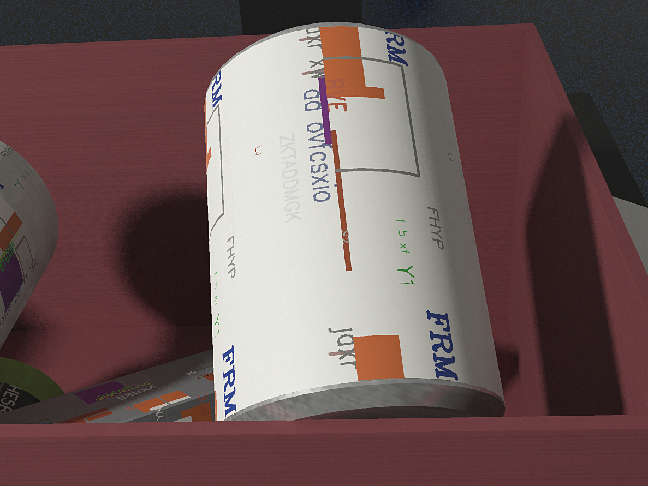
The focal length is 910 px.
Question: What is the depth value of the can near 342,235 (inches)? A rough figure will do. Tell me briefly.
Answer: Looks like 9 inches.

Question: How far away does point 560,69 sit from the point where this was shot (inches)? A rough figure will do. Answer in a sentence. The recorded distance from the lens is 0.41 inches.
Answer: It looks closer to 96 inches, so I'd double-check that 0.41 inches.

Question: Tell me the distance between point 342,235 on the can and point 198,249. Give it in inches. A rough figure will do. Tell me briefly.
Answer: Estimated: 11 inches.

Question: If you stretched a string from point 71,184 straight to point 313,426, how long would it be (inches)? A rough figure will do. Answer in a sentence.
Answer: It's about 12 inches.

